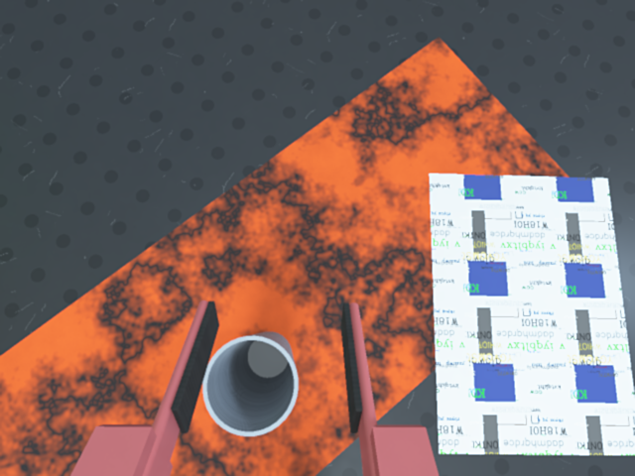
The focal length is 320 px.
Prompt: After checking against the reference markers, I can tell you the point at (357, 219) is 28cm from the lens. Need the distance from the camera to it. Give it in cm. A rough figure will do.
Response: The point at (357, 219) is at a depth of 28cm.

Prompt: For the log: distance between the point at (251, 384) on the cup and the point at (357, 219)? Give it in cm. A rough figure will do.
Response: The distance from the point at (251, 384) on the cup to the point at (357, 219) is 15cm.

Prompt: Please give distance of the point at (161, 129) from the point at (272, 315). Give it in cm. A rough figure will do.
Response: The straight-line distance between the point at (161, 129) and the point at (272, 315) is 19cm.

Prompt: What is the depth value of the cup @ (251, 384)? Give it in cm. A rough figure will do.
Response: Relative to the camera, the cup @ (251, 384) sits at a depth of 24cm.

